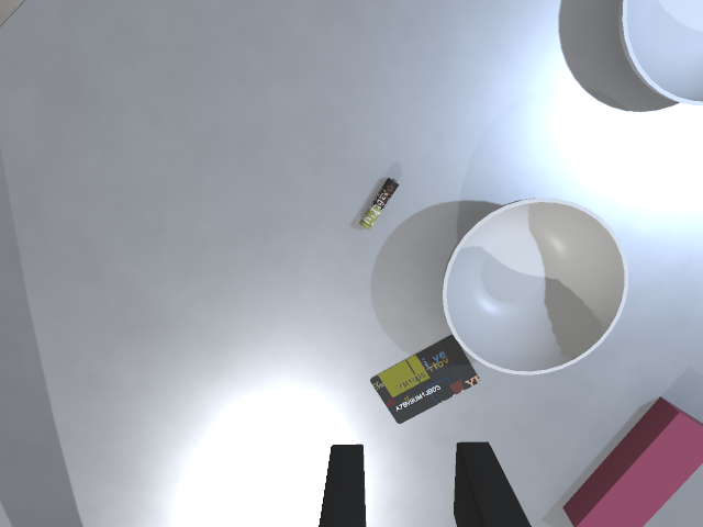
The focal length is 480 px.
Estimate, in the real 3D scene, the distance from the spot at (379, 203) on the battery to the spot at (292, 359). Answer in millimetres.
Roughly 160 millimeters.

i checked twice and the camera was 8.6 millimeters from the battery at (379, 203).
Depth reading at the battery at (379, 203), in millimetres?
I think there's been a mix-up: it looks like 386 millimeters, not 8.6 millimeters.

